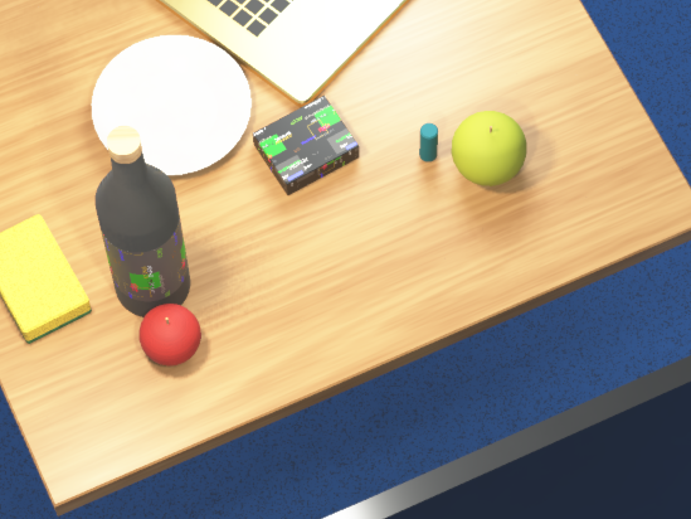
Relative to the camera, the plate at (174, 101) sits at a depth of 2.49 m.
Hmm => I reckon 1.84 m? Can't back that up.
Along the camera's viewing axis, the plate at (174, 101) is 2.49 m out.
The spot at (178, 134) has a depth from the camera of 2.48 m.
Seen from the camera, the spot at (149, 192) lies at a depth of 2.2 m.
